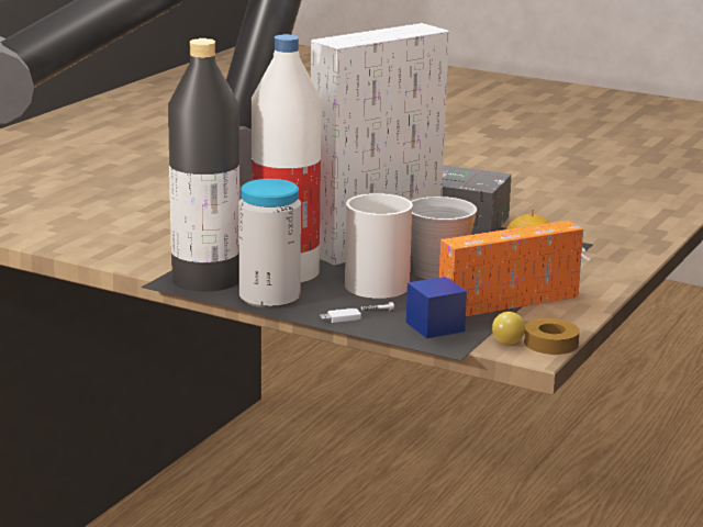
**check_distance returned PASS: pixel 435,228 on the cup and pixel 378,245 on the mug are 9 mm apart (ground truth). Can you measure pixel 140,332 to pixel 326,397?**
Roughly 67cm in a straight line.

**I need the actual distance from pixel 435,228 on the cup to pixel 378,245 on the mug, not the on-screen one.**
9 mm can't be right. It looks like about 9cm.

